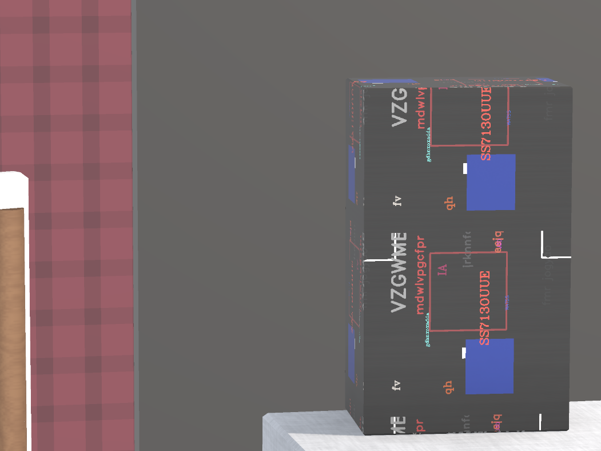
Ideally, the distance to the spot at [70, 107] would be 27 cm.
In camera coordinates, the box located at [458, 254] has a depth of 127 cm.
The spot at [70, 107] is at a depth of 341 cm.
